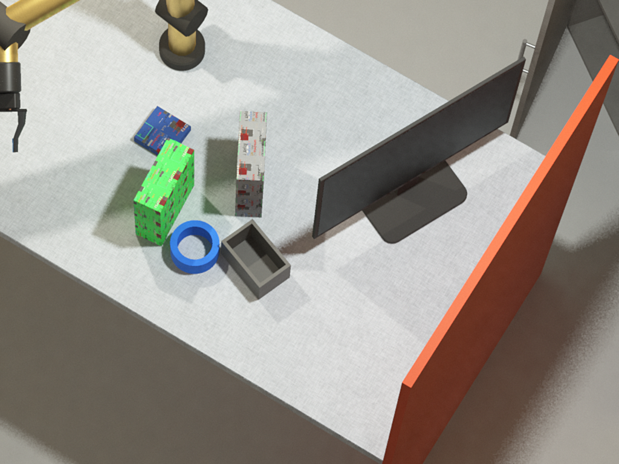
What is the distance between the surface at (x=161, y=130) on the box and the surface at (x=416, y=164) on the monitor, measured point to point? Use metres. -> 0.6 metres.
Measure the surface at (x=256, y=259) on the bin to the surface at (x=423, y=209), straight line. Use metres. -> 0.4 metres.
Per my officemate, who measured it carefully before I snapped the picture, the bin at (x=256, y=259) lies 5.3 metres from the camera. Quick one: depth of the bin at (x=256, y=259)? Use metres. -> 5.3 metres.
